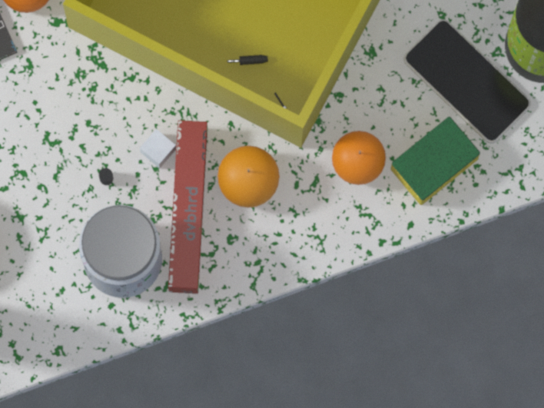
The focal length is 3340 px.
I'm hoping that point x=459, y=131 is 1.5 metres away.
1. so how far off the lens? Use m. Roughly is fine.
3.8
